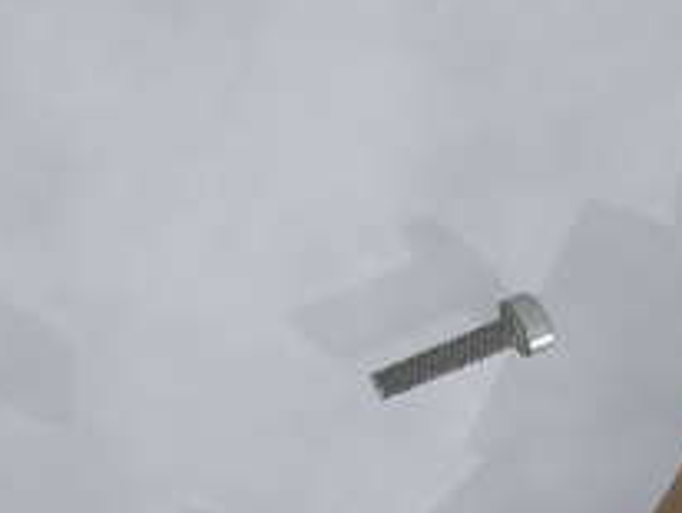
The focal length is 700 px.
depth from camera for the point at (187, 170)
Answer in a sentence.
The point at (187, 170) is at a depth of 166mm.
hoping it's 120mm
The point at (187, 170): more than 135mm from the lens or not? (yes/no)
yes
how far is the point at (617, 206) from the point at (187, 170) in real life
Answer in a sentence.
Measured in 3D, the distance from the point at (187, 170) to the point at (617, 206) is 106mm.
